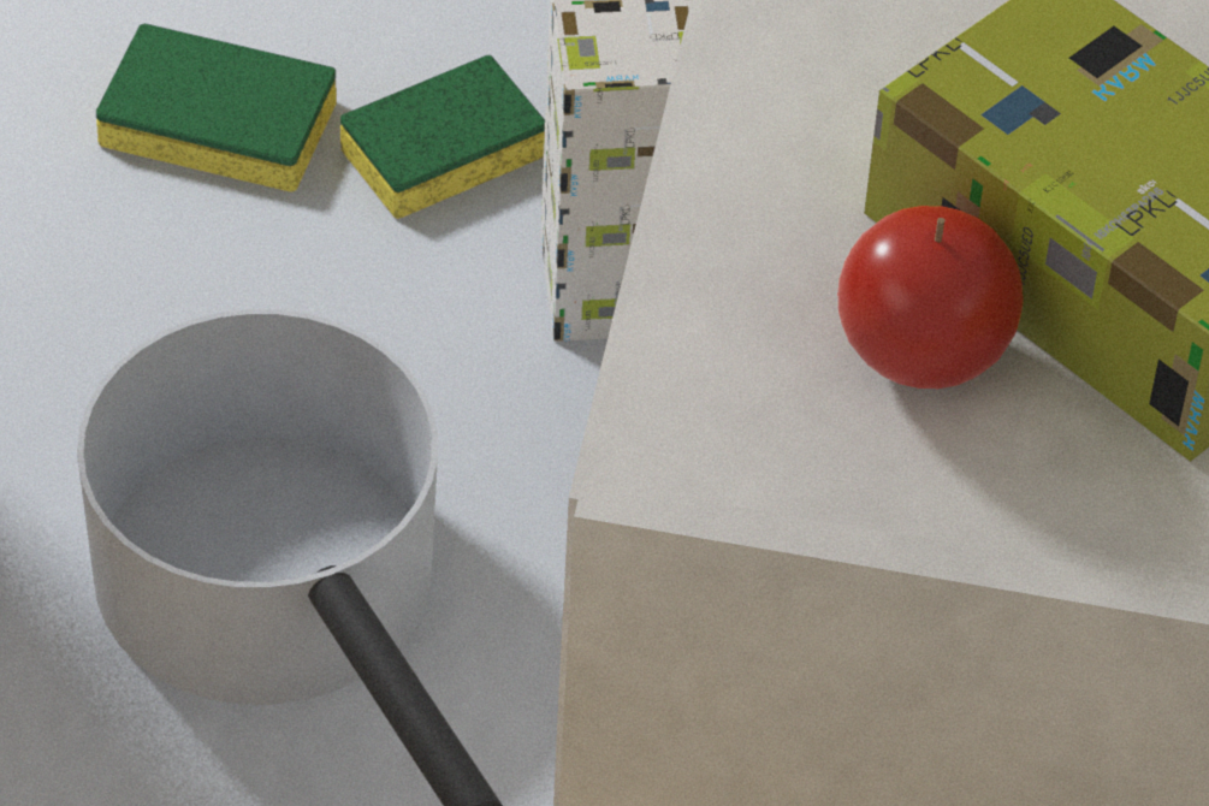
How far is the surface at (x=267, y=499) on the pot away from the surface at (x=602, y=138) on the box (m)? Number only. 0.24
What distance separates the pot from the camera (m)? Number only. 2.12
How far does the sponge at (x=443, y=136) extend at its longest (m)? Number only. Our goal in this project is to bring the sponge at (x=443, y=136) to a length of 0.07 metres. 0.1
